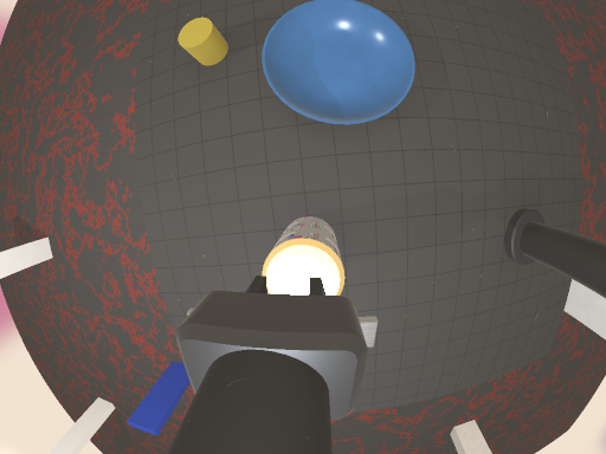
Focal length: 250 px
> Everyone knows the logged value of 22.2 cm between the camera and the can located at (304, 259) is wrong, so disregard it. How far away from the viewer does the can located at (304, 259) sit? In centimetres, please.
About 18.6 cm from the camera.
